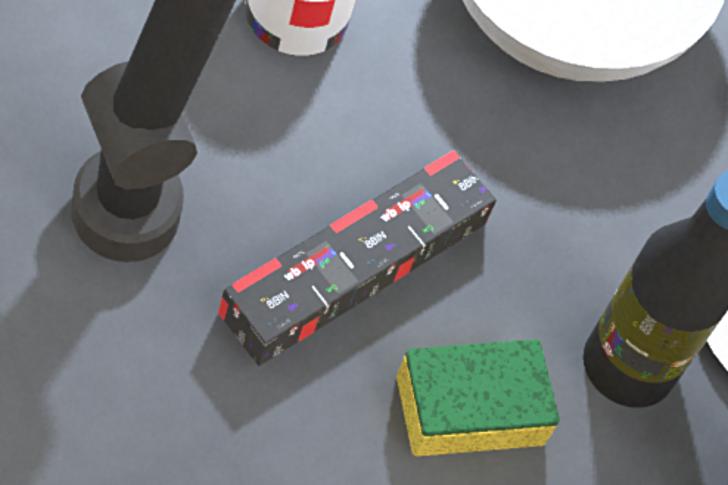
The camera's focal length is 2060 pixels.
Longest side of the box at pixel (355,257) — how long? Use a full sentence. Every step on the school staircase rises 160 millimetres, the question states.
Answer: The true length of the box at pixel (355,257), not its pixel size, is 194 millimetres.
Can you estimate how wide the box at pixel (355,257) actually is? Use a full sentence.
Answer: The box at pixel (355,257) has a width of 50 millimetres.
